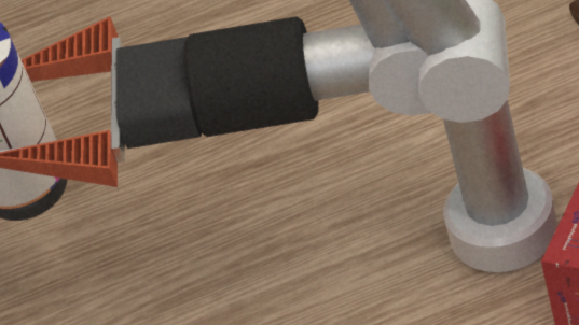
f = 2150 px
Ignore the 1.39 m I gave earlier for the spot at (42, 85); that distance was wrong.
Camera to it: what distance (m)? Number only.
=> 1.78
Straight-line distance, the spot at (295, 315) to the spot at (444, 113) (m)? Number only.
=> 0.21
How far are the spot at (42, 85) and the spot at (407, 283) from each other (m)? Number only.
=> 0.4
